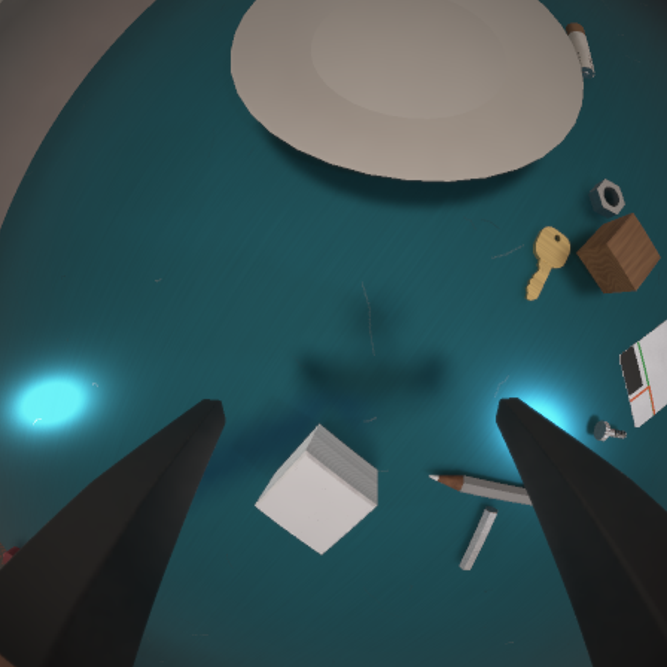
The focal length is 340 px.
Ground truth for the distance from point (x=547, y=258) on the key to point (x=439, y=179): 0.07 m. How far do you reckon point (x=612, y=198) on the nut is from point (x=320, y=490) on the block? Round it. Straight line: 0.22 m.
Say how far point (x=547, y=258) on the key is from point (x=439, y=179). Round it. Straight line: 0.07 m.
